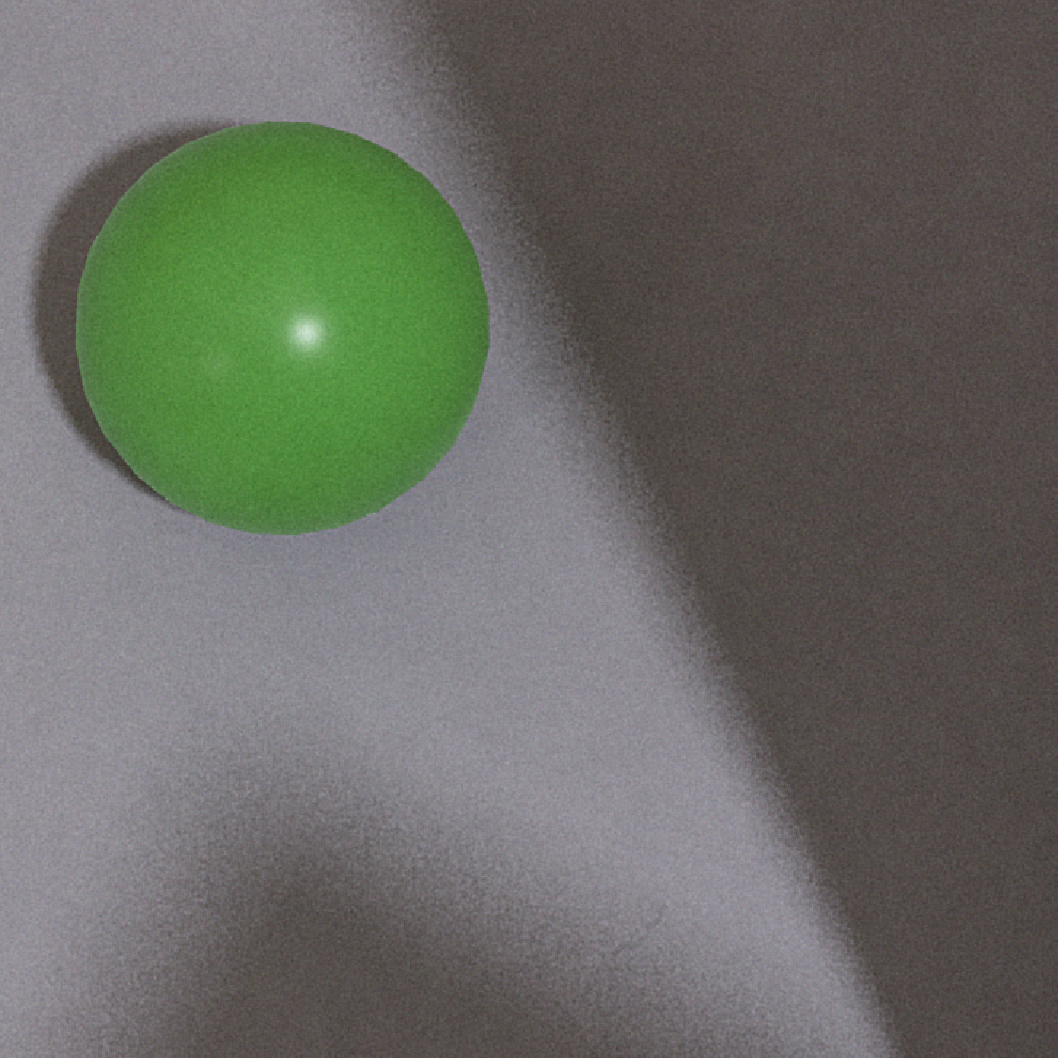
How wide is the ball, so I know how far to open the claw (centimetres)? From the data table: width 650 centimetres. It looks closer to 3.9 centimetres, so I'd double-check that 650 centimetres.
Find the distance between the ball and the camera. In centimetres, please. 29.4 centimetres
